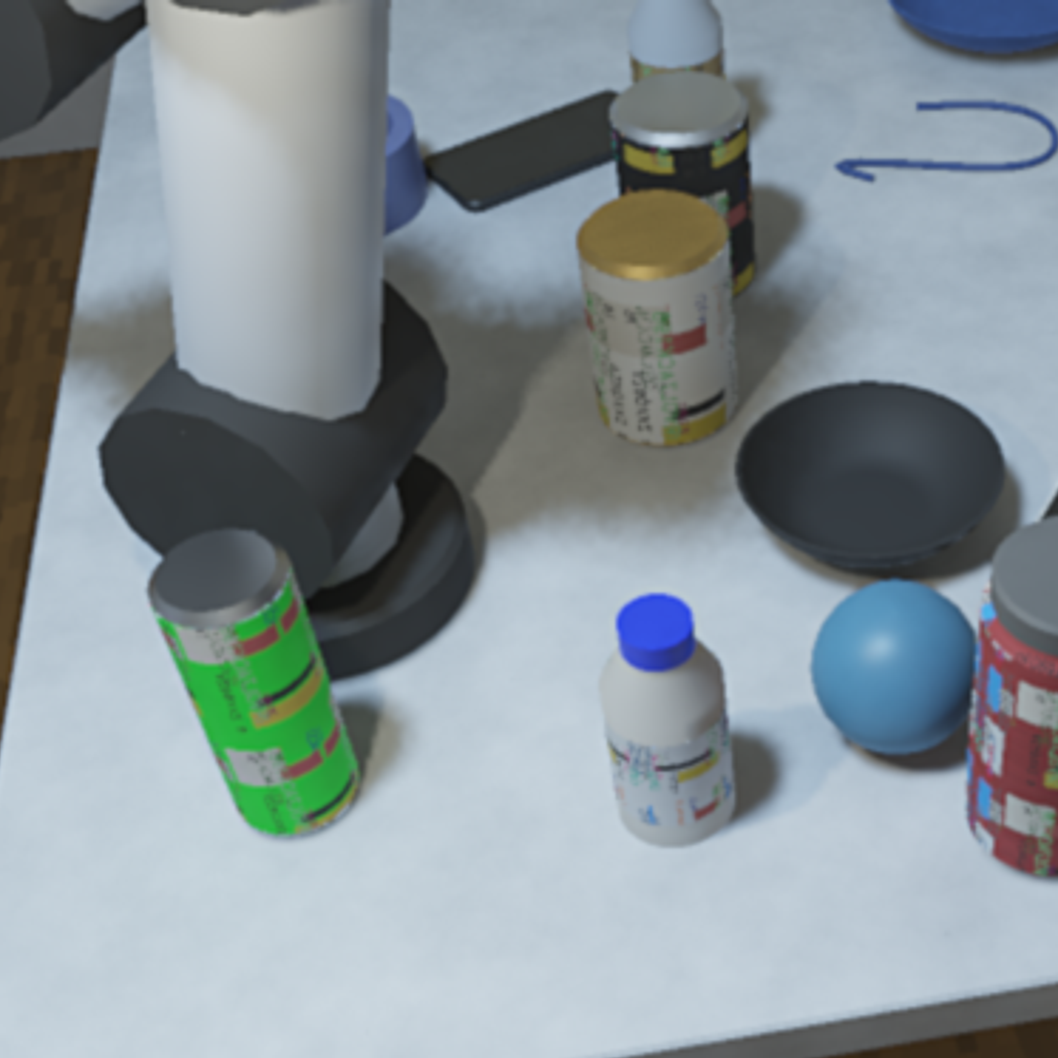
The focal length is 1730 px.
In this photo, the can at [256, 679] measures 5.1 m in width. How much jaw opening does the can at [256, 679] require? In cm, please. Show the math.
5.1 m can't be right, so I'll go by the picture.
Distance from the camera ≈ 67.3 cm
Edges: (193, 707), (320, 657)
Span in pixels = √((320 - 193)² + (707 - 657)²) = 136 px
Physical span = distance from the camera × span in pixels / focal length = 67.3 × 136 / 1730 = 5.3 cm
